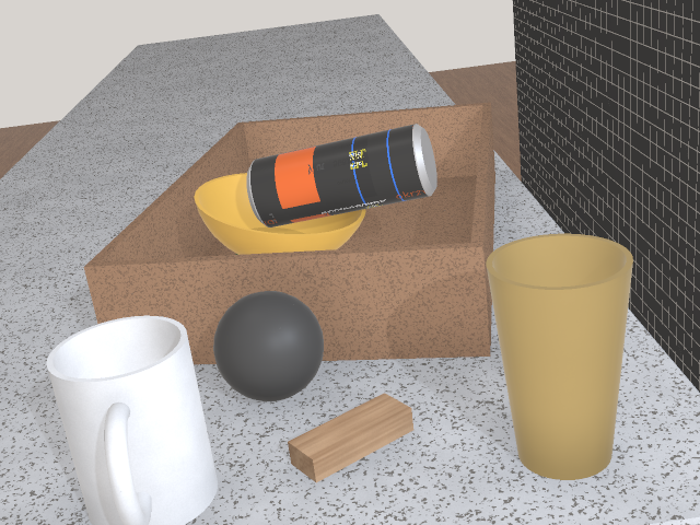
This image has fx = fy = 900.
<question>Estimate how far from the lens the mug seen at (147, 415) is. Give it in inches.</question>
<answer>about 16.6 inches</answer>
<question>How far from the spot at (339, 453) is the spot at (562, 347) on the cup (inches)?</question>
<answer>about 5.3 inches</answer>
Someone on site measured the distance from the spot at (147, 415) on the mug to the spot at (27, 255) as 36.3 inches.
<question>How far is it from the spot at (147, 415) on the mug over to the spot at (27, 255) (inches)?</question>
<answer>36.3 inches</answer>
